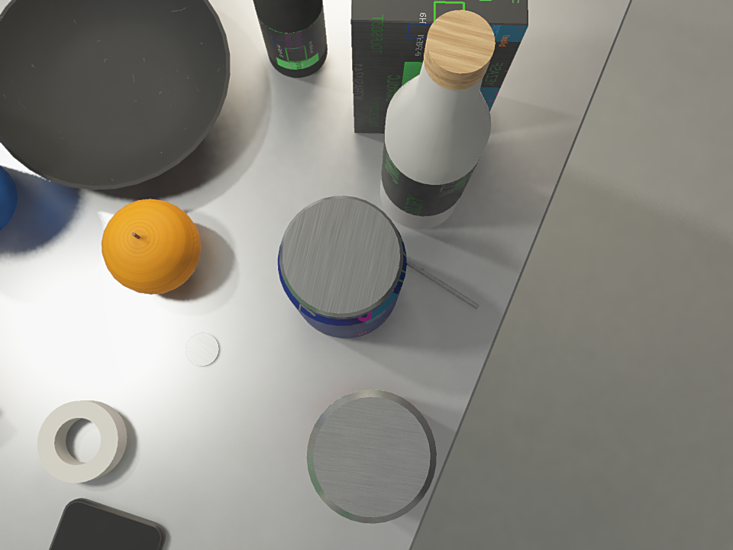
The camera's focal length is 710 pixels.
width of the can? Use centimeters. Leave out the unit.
7.3
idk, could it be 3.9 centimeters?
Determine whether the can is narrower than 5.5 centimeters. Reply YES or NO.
NO.
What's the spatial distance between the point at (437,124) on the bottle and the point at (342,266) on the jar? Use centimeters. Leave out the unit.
9.8
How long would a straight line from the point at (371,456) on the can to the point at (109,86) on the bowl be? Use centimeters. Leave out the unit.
35.2
